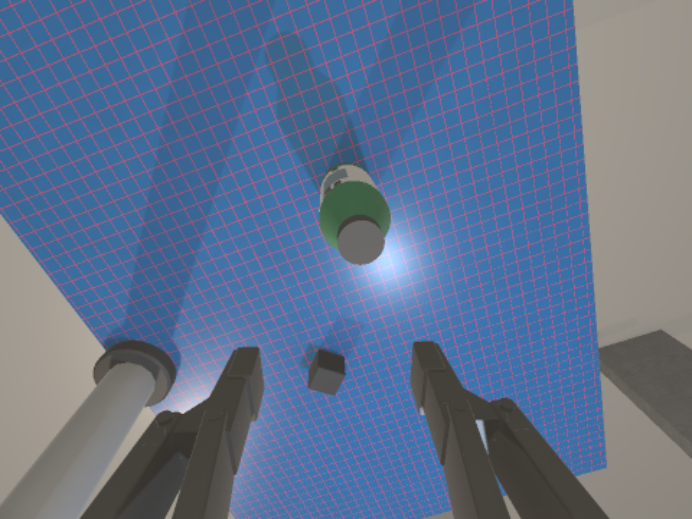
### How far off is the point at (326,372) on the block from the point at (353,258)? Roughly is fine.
around 24 cm

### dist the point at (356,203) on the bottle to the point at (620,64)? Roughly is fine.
around 138 cm

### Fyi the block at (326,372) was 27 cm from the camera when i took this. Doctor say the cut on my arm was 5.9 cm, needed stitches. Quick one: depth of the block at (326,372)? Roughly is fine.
27 cm

